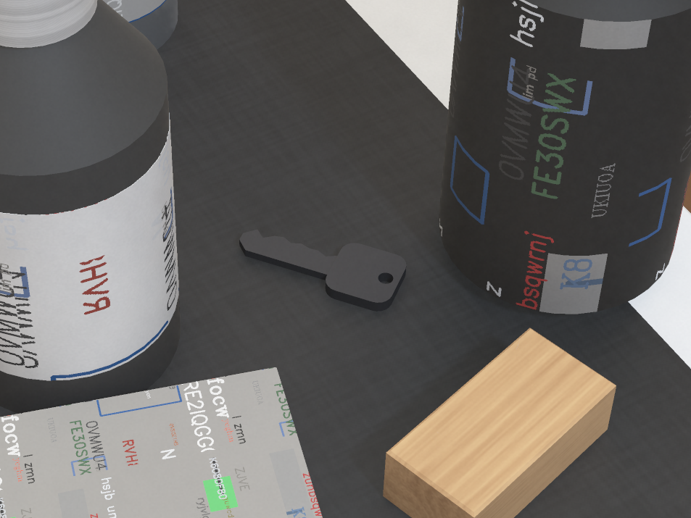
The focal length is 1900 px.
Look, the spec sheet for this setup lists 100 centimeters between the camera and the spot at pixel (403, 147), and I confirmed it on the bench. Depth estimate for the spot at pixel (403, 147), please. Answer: 100 centimeters
